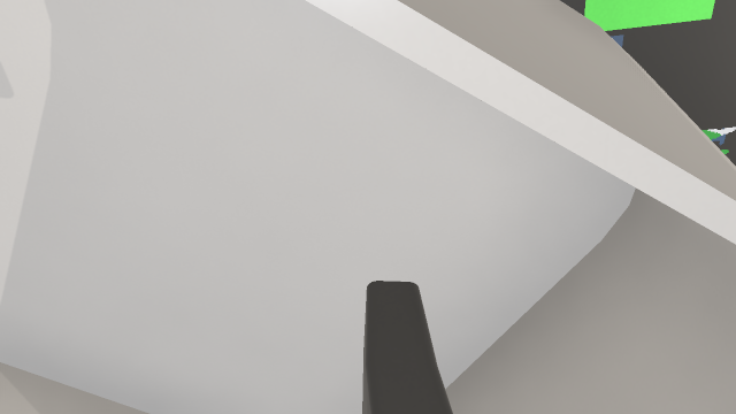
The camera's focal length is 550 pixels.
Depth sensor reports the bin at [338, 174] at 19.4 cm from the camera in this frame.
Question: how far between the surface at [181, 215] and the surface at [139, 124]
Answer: 3.8 cm.

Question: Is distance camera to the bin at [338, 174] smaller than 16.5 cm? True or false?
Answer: False.

